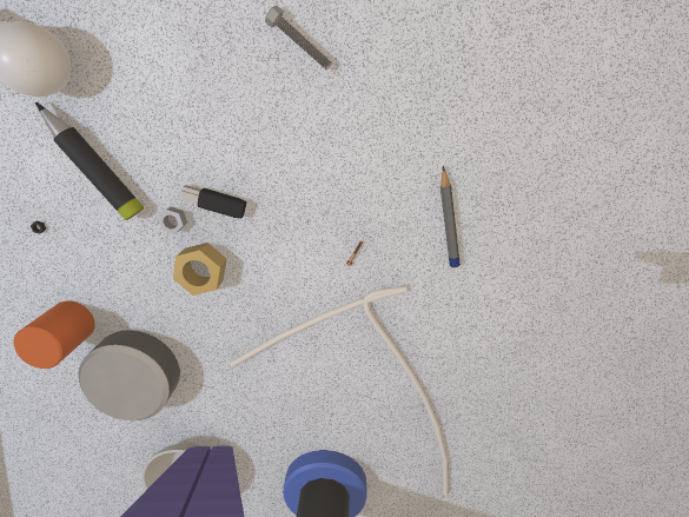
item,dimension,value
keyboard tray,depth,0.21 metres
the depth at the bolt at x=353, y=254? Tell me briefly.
About 0.382 metres from the camera.
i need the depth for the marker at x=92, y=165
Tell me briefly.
About 0.349 metres.
